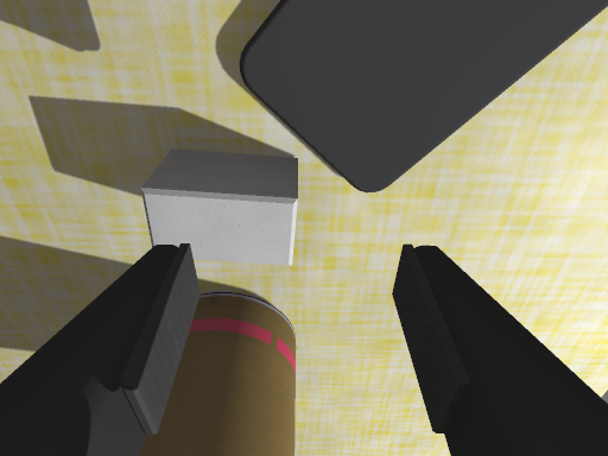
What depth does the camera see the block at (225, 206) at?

115 mm.

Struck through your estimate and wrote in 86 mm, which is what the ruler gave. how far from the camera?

86 mm.

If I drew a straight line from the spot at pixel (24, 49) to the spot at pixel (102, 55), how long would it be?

20 mm.

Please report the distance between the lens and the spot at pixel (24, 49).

91 mm.

